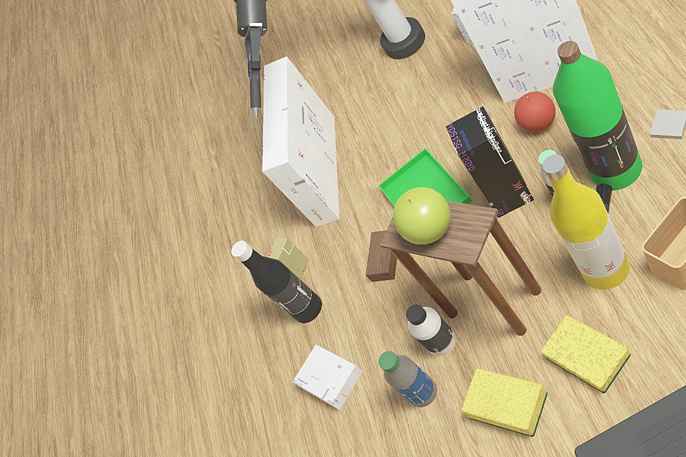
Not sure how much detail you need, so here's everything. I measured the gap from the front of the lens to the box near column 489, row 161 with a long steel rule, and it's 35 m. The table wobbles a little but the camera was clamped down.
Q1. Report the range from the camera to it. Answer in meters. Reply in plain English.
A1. It looks closer to 1.37 m, so I'd double-check that 35 m.

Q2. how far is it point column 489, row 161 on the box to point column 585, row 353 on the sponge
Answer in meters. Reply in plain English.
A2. Roughly 0.34 m in a straight line.

